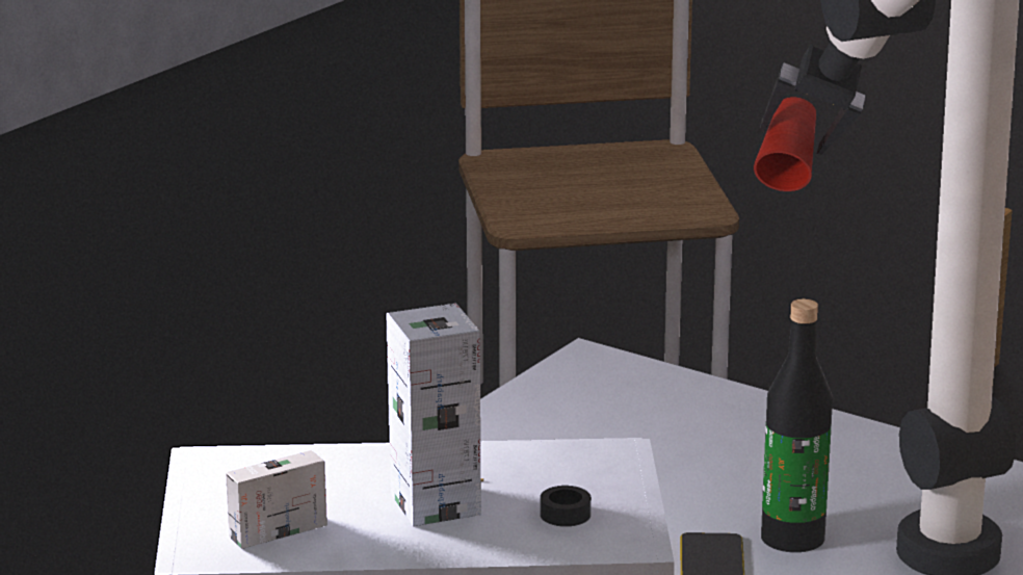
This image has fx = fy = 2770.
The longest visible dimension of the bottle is 0.31 m.
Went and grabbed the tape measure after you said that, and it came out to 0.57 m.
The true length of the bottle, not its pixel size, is 0.57 m.
